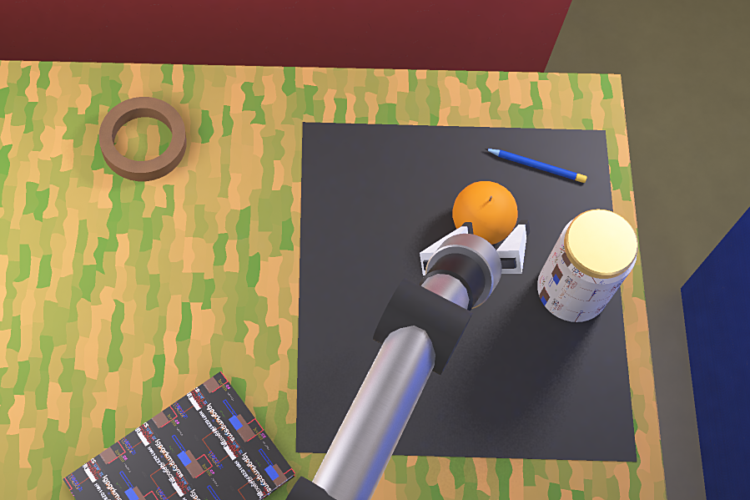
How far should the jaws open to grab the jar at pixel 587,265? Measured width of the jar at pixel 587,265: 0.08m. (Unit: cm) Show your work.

Real size = 8.0 cm (as stated)
No estimate is needed, so the answer is 8.0 cm.
